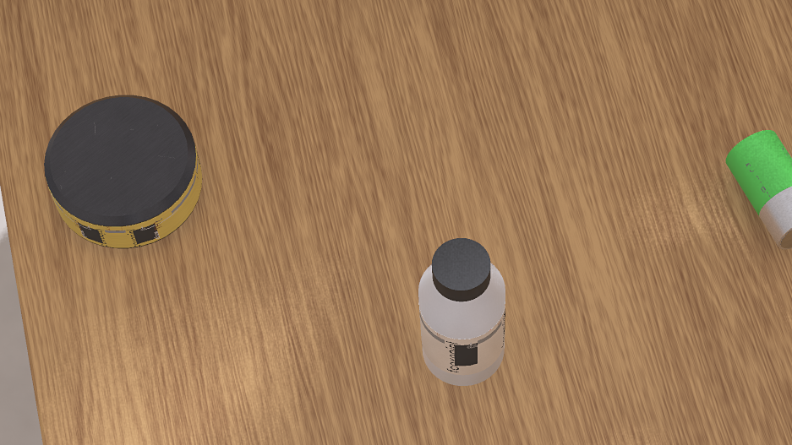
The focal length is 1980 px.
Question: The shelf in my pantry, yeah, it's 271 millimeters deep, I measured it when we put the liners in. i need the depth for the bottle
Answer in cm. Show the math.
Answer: Physical span ≈ 4.4 cm
Edge pixels: (419, 312), (505, 312)
Apparent span = 505 − 419 = 86 px
Depth = focal length × physical span ÷ apparent span = 1980 × 4.4 ÷ 86 = 101.3 cm
